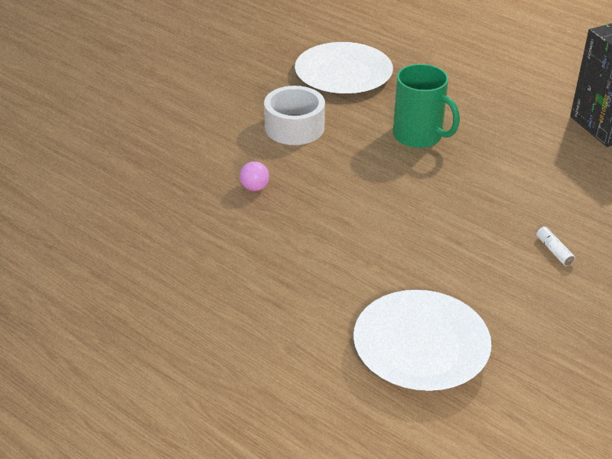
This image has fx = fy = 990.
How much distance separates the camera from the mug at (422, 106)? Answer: The mug at (422, 106) sits about 147.7 cm away.
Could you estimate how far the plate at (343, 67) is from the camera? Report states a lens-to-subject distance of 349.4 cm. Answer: No need to estimate: it's 349.4 cm.
